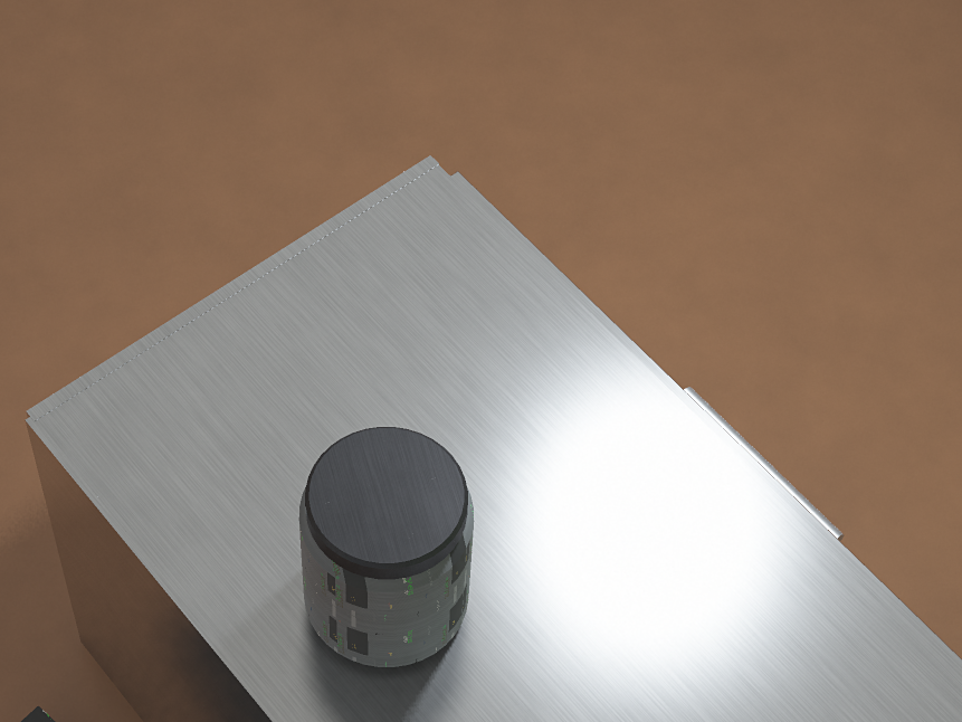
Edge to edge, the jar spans 8.4 cm.
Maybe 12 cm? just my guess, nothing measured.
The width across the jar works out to 8.4 cm.
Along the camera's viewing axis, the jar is 108.2 cm out.
